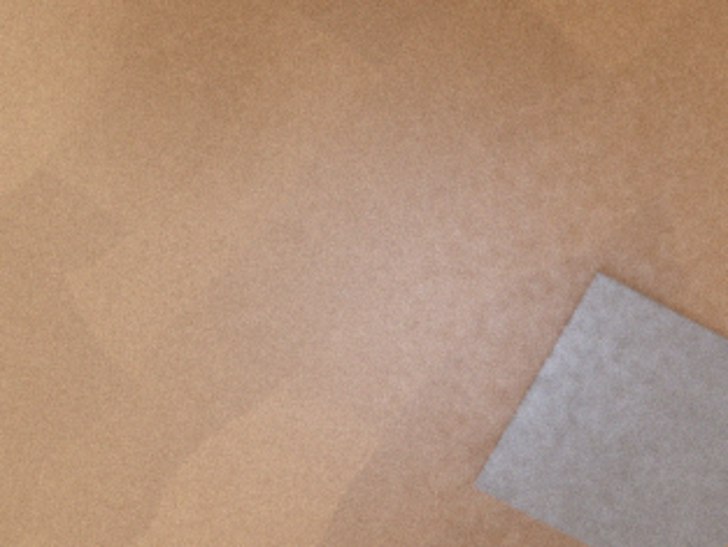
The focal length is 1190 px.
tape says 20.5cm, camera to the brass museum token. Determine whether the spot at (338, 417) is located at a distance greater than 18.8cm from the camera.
yes
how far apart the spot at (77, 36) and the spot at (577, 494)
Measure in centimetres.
12.3
